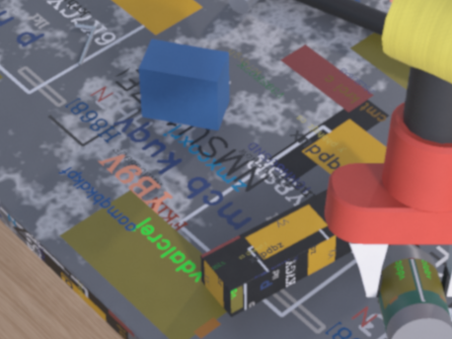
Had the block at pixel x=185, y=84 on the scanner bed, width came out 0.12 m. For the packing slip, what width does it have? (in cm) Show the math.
Real size = 12.0 cm (your figure)
So the width is 12.0 cm.
